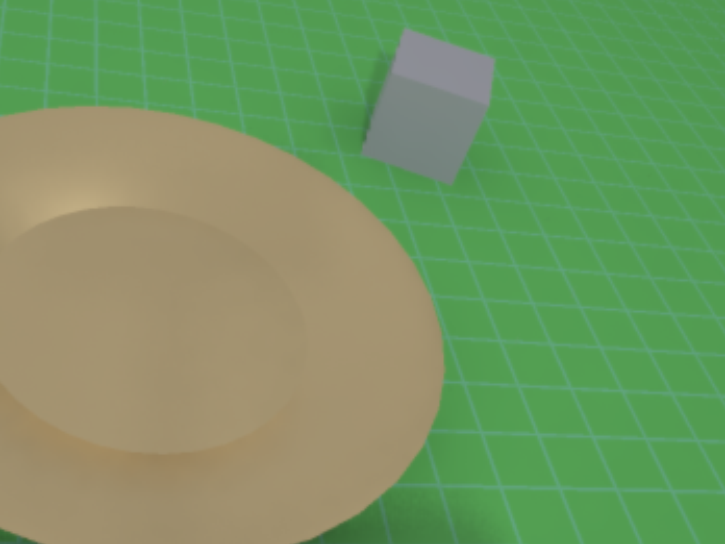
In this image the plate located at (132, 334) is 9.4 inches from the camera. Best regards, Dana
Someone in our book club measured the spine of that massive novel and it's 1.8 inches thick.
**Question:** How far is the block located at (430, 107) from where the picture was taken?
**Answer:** ~12.7 inches.

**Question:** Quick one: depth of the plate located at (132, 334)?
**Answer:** 9.4 inches.

